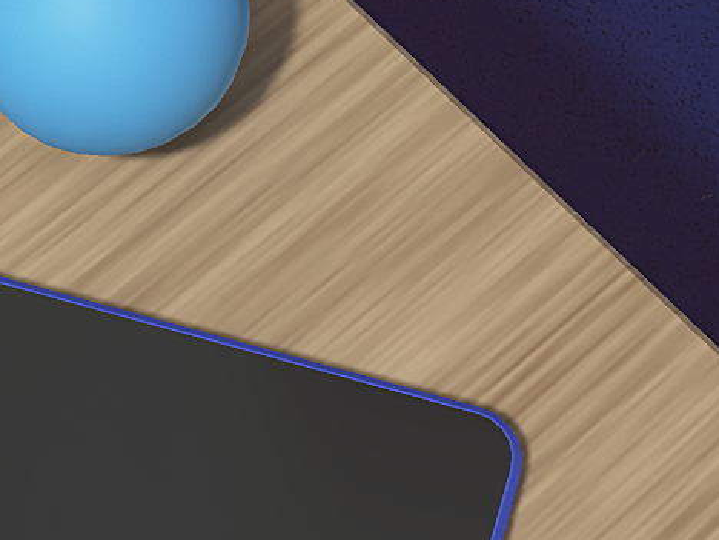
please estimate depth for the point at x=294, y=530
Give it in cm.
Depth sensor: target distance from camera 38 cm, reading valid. Using the given value, 38 cm.
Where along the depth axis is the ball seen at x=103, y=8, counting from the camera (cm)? 37.3 cm from the camera.
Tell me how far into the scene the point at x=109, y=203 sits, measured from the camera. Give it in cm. 41.6 cm.
